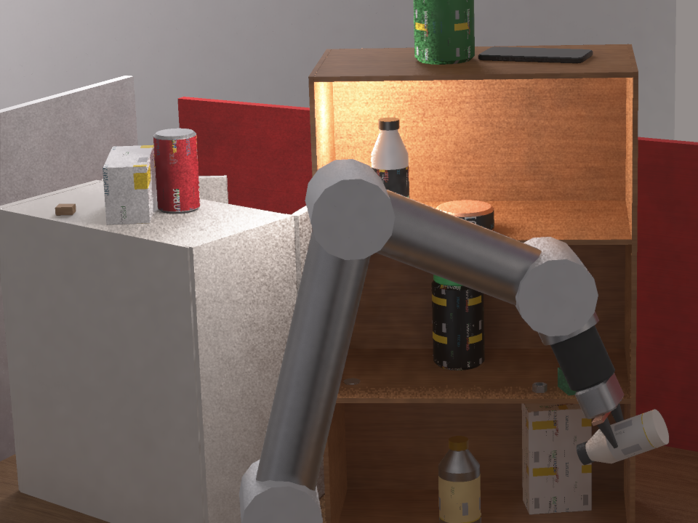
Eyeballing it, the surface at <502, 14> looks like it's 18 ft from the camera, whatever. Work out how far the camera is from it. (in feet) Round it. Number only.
23
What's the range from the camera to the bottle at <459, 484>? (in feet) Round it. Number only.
10
